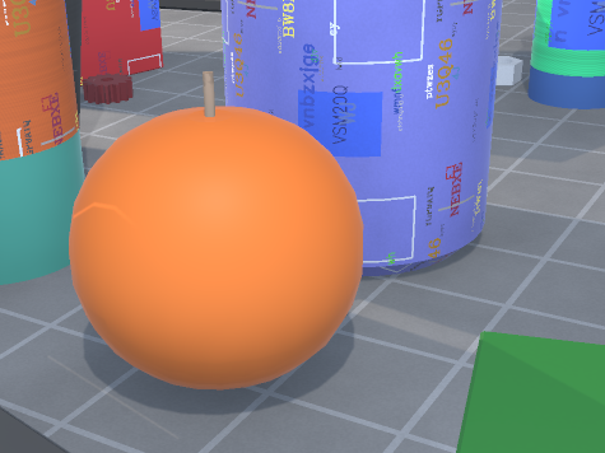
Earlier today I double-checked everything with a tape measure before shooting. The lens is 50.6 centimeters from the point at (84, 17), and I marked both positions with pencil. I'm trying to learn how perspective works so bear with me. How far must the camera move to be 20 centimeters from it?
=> 30.6 centimeters
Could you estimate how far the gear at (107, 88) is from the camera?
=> 48.1 centimeters
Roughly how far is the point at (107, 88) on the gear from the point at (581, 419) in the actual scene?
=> 39.4 centimeters
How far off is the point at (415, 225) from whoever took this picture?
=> 29.2 centimeters
